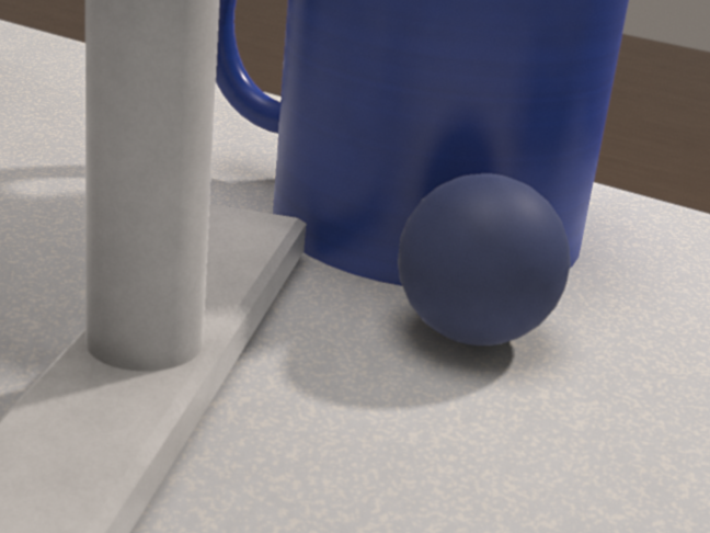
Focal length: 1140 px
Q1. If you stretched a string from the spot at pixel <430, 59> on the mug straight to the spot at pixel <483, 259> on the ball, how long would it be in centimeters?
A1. Approx. 5.5 cm.

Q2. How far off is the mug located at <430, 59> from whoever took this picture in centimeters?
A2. Approx. 27.2 cm.

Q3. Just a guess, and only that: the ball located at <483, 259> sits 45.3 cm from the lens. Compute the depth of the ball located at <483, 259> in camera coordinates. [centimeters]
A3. Approx. 24.7 cm.

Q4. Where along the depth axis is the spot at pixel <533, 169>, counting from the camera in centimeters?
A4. Approx. 28.8 cm.

